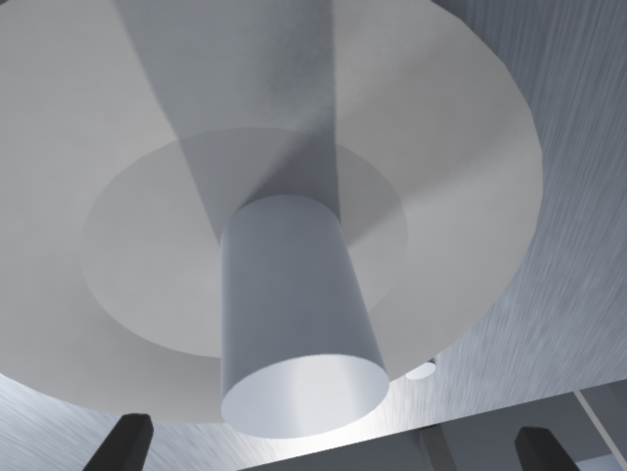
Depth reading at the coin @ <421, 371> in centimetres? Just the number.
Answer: 24.5
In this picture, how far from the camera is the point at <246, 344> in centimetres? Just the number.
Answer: 10.4
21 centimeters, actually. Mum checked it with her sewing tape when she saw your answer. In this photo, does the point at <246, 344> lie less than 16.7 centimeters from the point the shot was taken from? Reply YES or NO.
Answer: NO.
